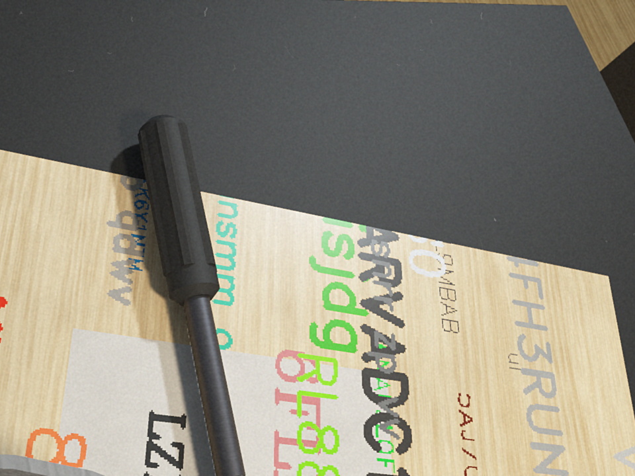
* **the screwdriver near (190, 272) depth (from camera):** 27.9 cm
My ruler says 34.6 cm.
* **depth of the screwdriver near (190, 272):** 34.6 cm
